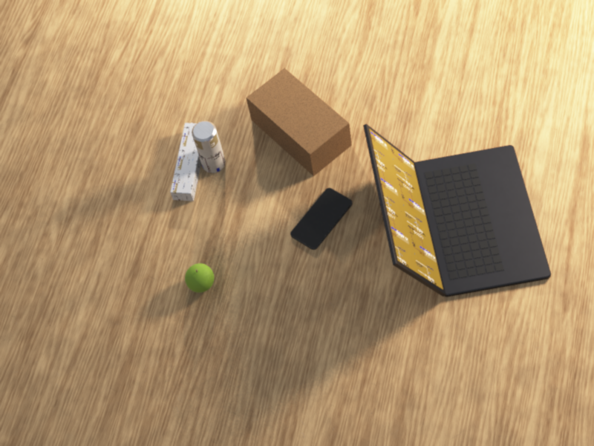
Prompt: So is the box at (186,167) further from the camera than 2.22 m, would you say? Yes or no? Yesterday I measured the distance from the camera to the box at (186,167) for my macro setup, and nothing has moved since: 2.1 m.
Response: no

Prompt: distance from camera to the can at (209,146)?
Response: 2.04 m

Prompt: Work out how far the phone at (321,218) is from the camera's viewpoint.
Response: 2.04 m

